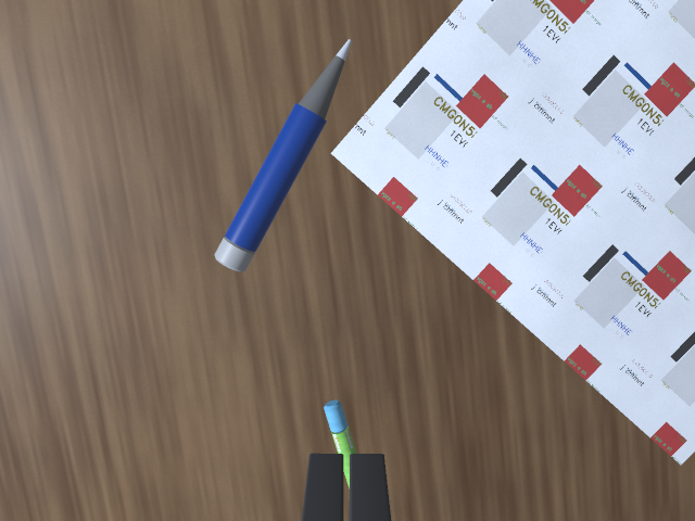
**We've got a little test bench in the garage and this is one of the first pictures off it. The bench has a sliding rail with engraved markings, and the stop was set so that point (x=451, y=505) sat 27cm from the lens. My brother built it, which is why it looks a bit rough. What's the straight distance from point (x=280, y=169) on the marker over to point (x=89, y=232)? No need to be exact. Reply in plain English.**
8cm

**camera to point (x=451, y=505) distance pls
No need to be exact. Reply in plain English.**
The depth is 27cm.

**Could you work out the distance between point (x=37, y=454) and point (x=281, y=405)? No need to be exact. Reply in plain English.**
11cm

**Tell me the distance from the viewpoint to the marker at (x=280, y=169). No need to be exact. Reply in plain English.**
Depth: 23cm.

